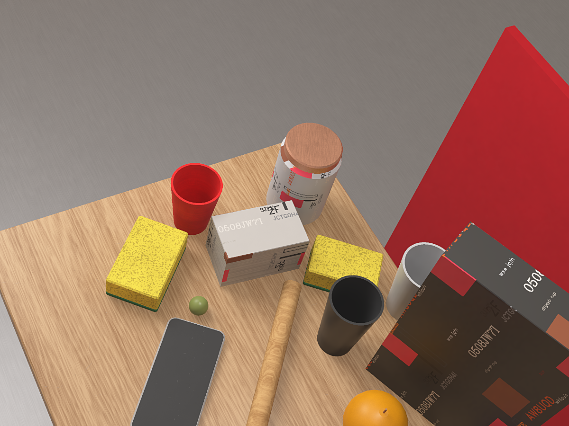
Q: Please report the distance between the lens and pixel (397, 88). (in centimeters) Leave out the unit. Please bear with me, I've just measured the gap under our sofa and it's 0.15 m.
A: 262
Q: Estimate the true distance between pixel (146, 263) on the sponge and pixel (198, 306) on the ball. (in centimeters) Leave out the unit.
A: 8.5
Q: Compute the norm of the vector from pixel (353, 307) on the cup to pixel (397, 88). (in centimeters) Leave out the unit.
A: 172
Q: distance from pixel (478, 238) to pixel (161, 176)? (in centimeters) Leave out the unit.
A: 153.4
